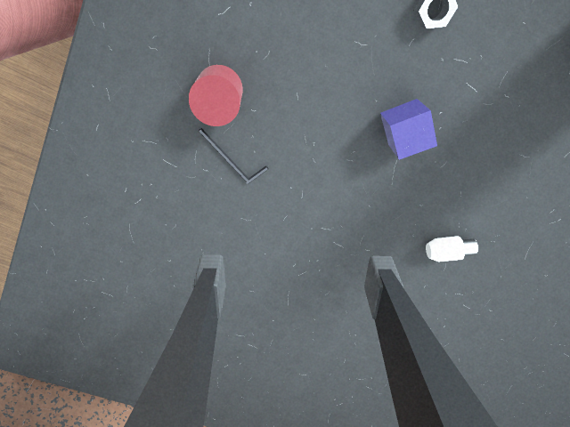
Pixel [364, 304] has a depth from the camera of 361mm.
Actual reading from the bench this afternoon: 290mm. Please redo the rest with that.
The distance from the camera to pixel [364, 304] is 290mm.
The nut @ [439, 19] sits 179mm from the camera.
